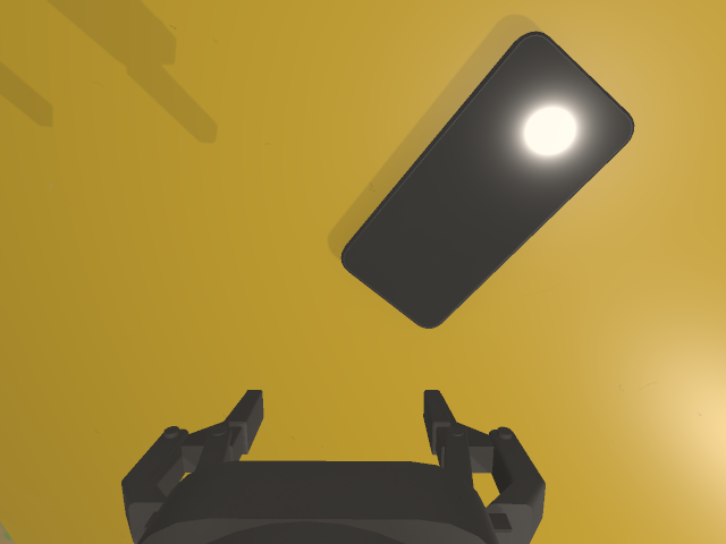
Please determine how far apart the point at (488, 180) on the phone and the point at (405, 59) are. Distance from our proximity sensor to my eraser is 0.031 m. 0.07 m
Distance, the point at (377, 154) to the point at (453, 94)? 0.046 m
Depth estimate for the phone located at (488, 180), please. 0.211 m
